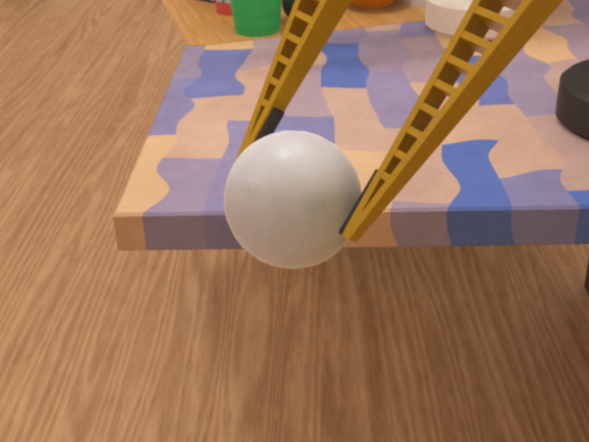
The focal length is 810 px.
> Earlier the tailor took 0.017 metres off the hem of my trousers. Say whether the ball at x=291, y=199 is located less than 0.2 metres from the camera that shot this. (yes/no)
No.
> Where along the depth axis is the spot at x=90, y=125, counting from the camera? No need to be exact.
Around 2.43 metres.
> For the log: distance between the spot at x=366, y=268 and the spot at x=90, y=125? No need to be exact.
Around 1.13 metres.
